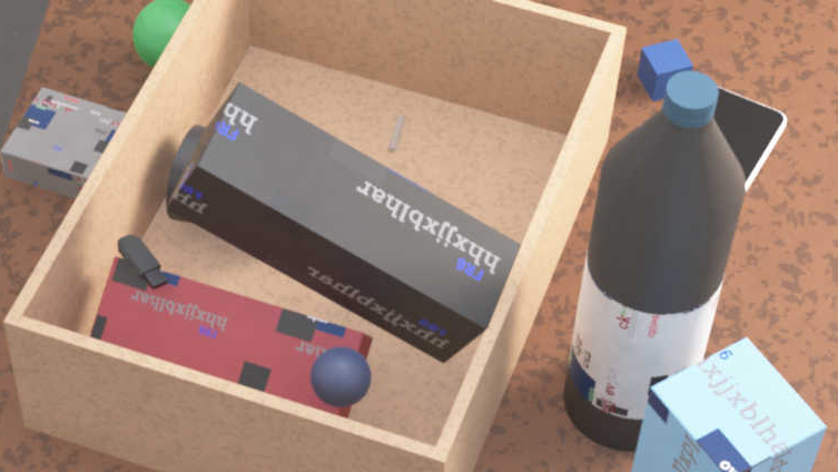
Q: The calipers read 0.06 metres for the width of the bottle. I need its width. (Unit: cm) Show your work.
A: Real size ≈ 6.0 cm (your figure)
No estimate is needed, so the answer is 6.0 cm.
